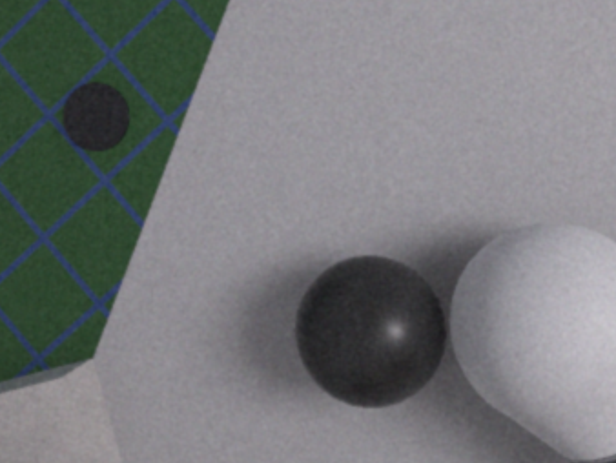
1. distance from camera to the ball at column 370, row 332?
208 millimetres
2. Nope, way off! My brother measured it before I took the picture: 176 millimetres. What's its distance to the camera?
176 millimetres
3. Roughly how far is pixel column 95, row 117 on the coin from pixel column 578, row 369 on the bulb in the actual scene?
138 millimetres
